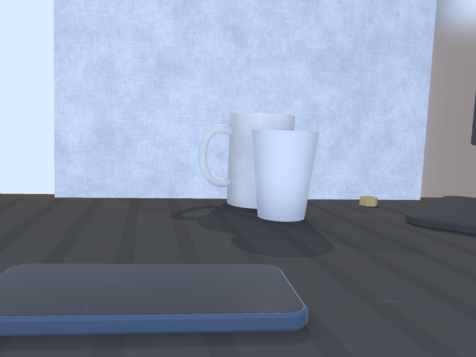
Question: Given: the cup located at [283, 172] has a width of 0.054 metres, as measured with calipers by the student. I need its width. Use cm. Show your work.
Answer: Real span = 5.4 cm (your figure)
Answer: 5.4 cm
